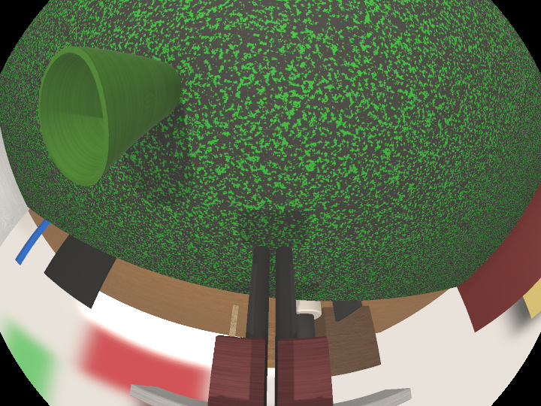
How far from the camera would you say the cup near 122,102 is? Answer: roughly 55 mm
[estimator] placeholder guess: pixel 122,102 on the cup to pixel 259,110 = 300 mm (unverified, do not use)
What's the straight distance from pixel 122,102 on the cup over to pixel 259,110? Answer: roughly 100 mm
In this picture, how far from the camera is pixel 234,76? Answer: roughly 116 mm
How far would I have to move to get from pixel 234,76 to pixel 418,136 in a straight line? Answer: roughly 174 mm
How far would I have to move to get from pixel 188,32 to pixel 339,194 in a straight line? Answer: roughly 200 mm
